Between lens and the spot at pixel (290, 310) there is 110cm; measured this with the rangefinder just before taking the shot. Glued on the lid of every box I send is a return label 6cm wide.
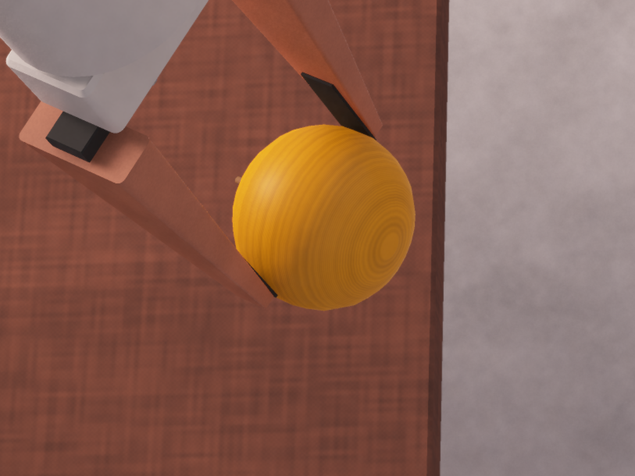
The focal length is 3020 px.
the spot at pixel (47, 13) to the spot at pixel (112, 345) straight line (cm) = 42
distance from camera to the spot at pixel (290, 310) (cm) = 110
